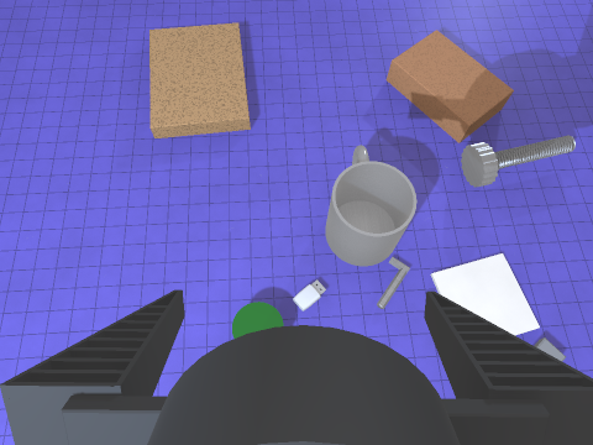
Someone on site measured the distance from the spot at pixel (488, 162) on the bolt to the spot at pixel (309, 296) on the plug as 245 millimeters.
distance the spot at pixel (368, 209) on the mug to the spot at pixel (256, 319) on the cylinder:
181 millimeters
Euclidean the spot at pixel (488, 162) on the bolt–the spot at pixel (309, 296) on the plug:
245 millimeters
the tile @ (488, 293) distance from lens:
491 millimeters
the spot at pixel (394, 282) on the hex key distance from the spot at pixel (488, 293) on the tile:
100 millimeters
